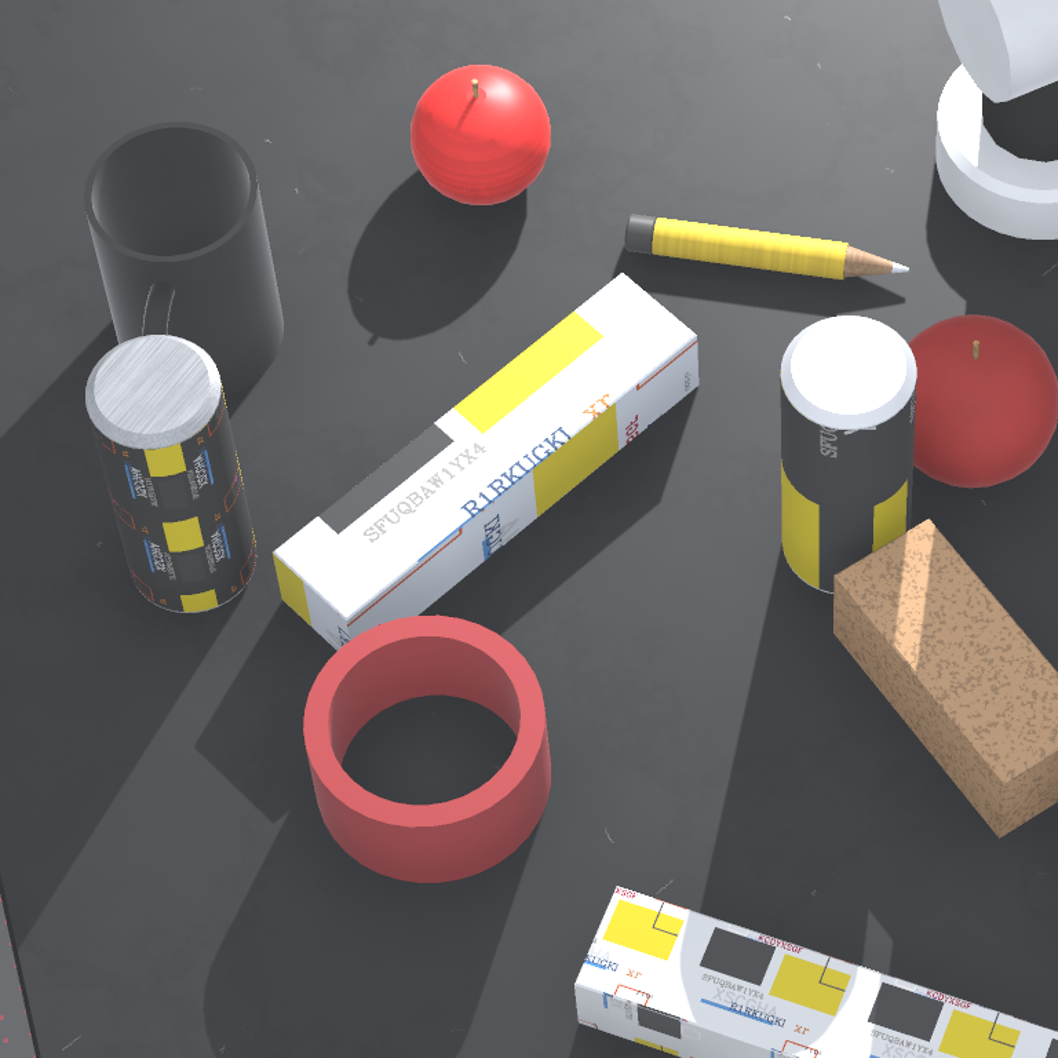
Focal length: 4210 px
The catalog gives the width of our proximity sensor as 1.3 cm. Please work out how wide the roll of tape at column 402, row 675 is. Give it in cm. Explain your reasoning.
Distance from the camera ≈ 164.8 cm
Opposite edges: (311, 768), (546, 729)
Apparent span = √((546 - 311)² + (768 - 729)²) = 238 px
True span = distance from the camera · apparent span / focal length = 164.8 · 238 / 4210 = 9.3 cm
